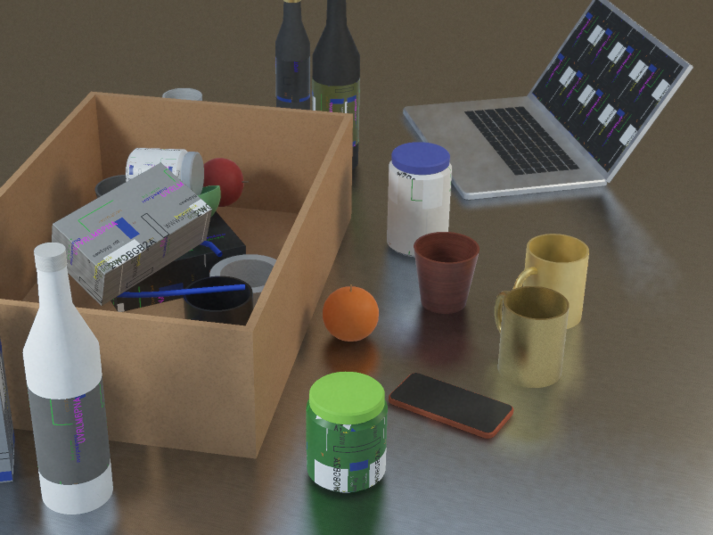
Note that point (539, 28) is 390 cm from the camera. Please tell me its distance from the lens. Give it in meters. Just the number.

3.9

